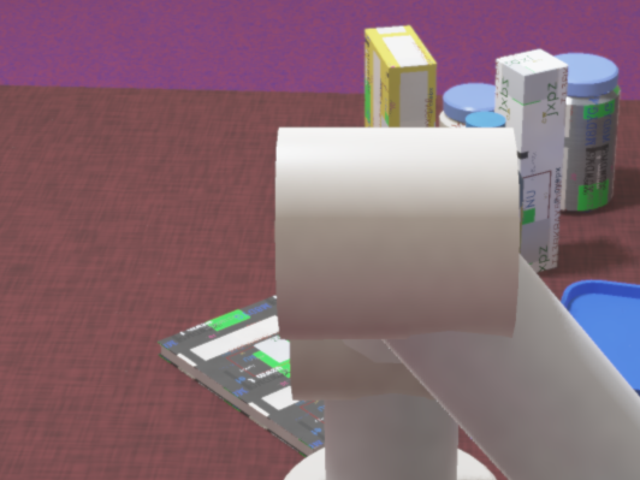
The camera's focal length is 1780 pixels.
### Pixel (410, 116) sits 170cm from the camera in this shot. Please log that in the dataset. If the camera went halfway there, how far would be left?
85cm

